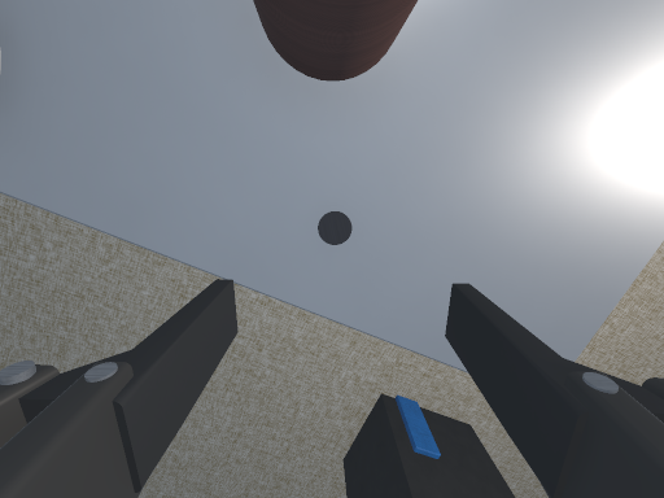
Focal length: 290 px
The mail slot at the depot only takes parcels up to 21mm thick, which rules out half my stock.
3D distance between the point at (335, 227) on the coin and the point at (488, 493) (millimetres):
1403
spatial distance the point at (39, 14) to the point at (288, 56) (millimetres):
146
